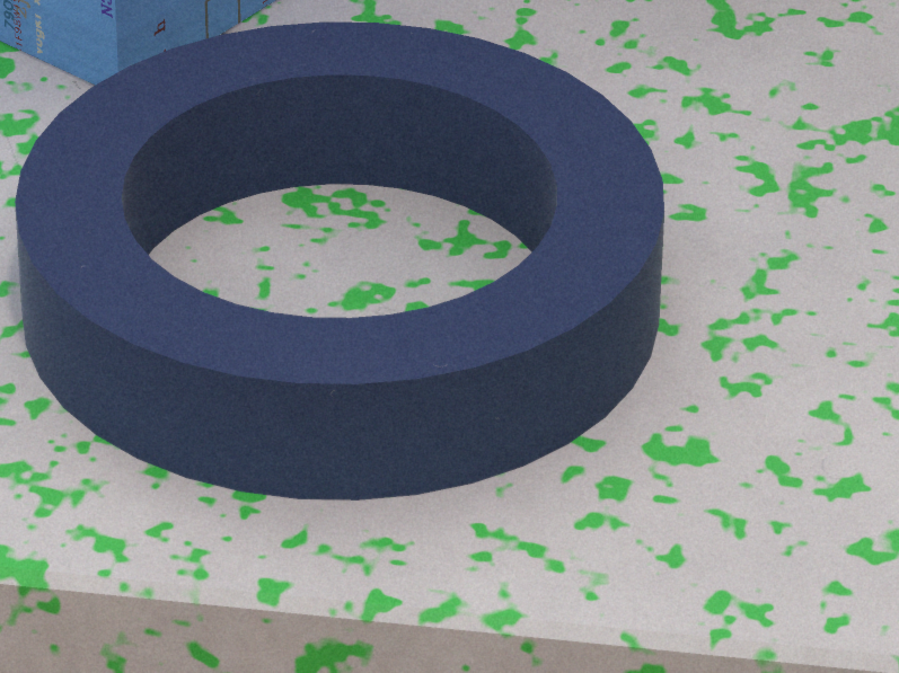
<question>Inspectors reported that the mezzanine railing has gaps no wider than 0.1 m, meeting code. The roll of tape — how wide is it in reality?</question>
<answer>0.11 m.</answer>
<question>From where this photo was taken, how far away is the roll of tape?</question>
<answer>0.65 m.</answer>
